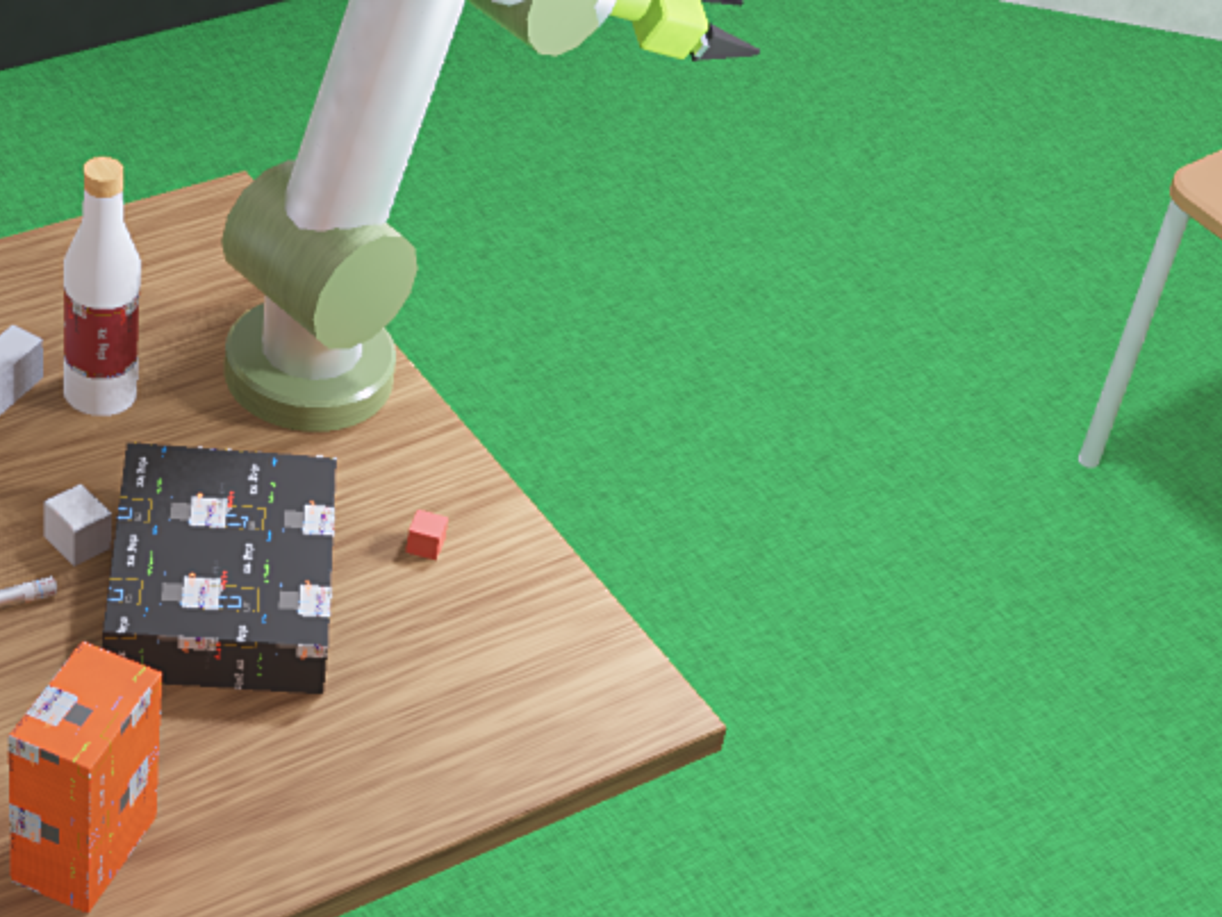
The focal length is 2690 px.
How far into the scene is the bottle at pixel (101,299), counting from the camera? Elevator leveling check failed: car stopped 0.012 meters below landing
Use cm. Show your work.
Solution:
Actual size ≈ 5.7 cm
Opposite edges: (64, 286), (137, 286)
Apparent size = 137 - 64 = 73 px
Depth = focal length · actual size / apparent size = 2690 · 5.7 / 73 = 210.0 cm
